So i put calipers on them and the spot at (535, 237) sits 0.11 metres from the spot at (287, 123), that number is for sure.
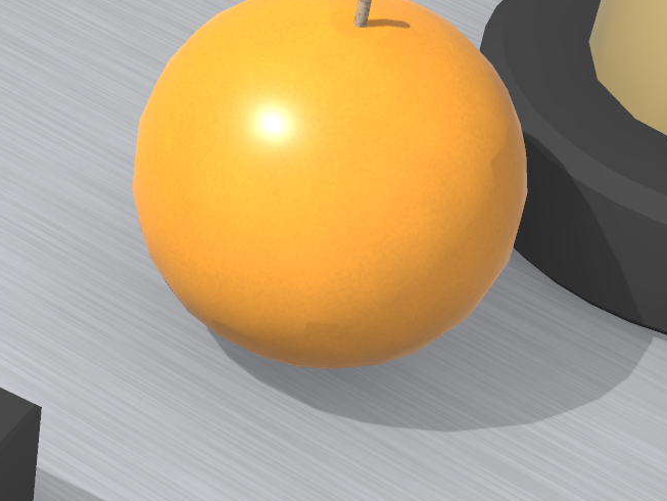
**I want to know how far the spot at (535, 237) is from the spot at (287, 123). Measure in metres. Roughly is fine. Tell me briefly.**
It comes to 0.11 metres.

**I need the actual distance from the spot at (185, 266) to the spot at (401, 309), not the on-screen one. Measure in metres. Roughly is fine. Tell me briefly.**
Straight line: 0.05 metres.

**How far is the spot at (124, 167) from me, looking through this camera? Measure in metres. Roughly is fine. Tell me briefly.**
The camera is 0.51 metres from the spot at (124, 167).

